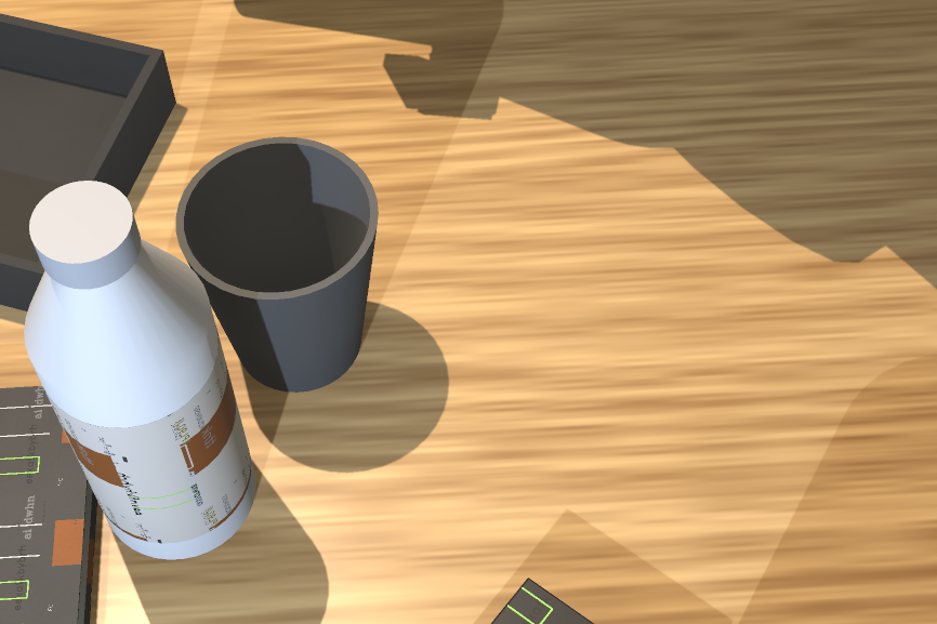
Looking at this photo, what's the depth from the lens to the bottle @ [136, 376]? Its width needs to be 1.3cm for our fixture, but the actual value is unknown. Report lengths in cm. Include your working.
Actual span ≈ 5.8 cm
Edge pixels: (53, 406), (217, 330)
Span in pixels = sqrt((217 - 53)^2 + (406 - 330)^2) = 181 px
Focal length ≈ 1480 px
Distance from the camera = focal length * actual span / span in pixels = 1480 * 5.8 / 181 = 47.4 cm
